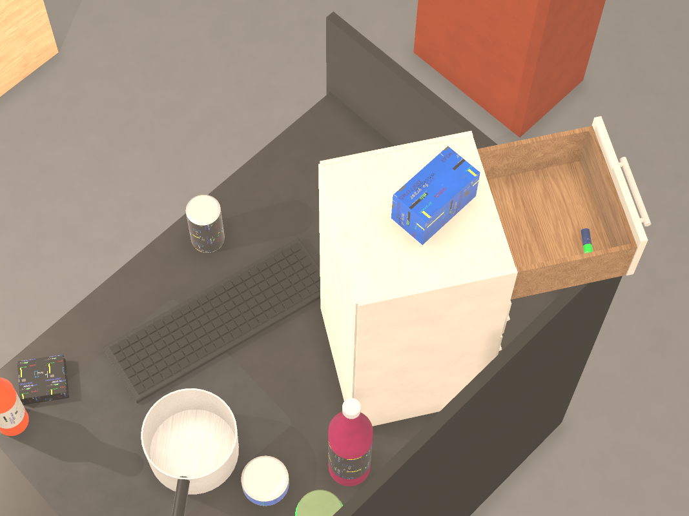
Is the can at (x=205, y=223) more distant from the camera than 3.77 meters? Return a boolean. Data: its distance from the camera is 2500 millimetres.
false

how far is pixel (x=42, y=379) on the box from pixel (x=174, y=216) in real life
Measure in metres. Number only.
0.89

